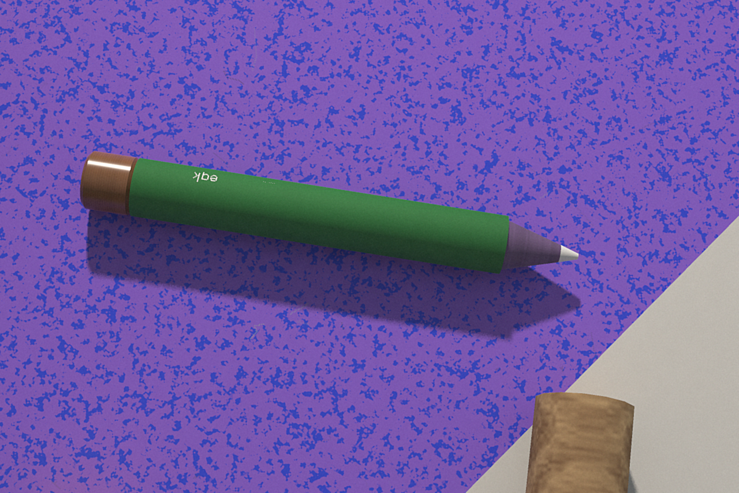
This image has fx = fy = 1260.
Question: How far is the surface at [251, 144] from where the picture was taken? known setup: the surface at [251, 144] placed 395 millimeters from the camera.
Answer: 395 millimeters.

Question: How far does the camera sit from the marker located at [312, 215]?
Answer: 371 millimeters.

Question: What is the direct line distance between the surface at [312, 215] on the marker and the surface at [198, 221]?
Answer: 34 millimeters.

